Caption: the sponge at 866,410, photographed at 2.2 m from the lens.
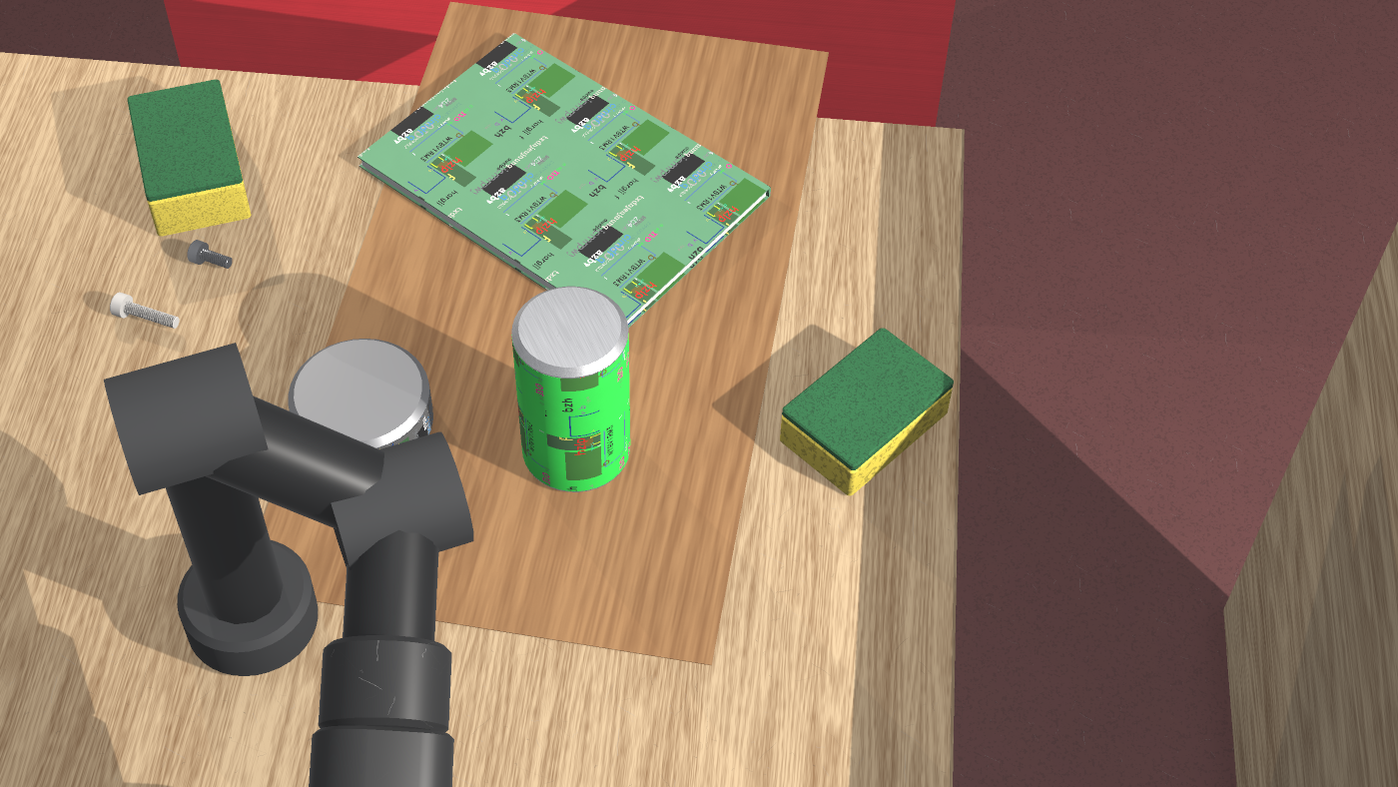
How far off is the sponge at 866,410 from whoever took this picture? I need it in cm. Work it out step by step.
Distance from the camera ≈ 220.0 cm (as stated)
So the depth is 220.0 cm.
